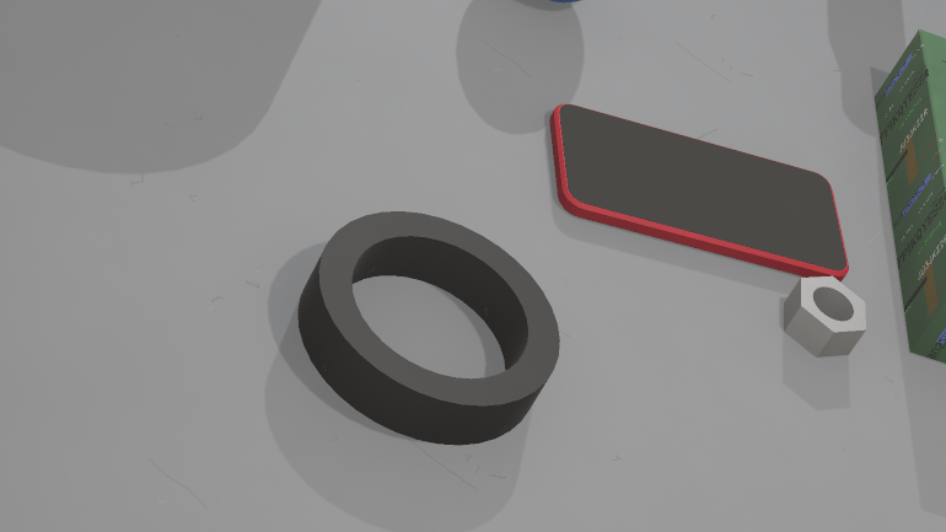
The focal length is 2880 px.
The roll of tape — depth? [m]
1.111m.
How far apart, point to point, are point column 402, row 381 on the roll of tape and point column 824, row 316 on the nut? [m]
0.232m.
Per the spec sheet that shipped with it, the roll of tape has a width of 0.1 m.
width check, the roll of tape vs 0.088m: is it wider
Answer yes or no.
Yes.
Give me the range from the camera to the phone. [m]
1.291m.
